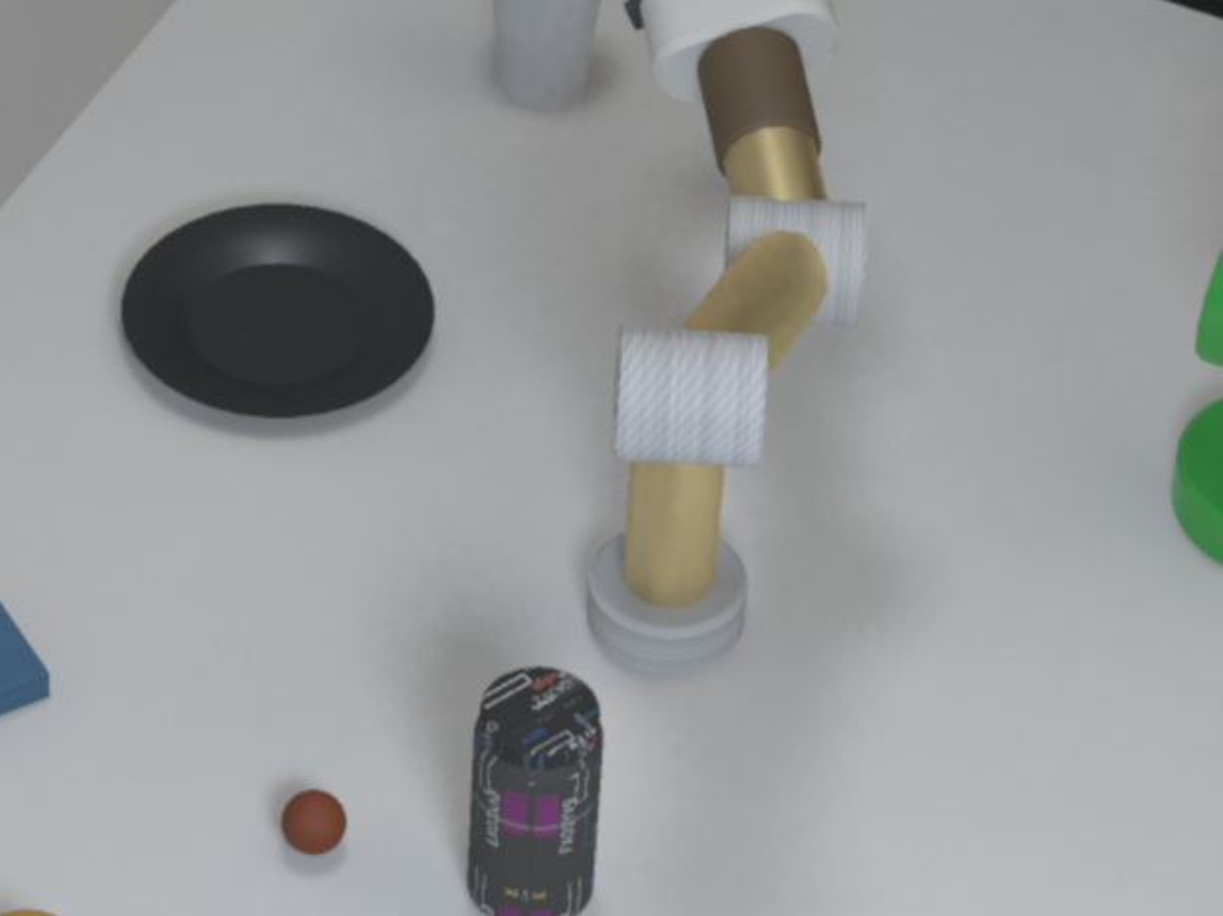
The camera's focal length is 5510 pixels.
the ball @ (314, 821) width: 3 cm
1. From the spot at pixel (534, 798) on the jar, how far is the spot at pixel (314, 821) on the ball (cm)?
It comes to 13 cm.
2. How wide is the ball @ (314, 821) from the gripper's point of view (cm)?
You said it's 3 cm.
